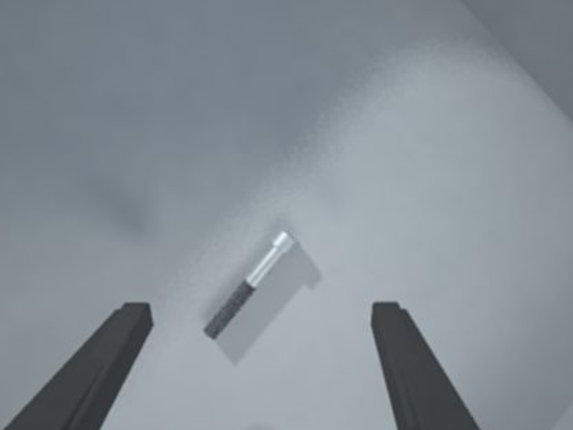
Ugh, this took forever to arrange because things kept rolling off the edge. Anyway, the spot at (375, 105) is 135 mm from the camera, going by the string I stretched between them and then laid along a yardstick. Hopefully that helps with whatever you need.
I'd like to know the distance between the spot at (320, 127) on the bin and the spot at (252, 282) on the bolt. 59 mm
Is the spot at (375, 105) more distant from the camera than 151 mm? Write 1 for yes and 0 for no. 0
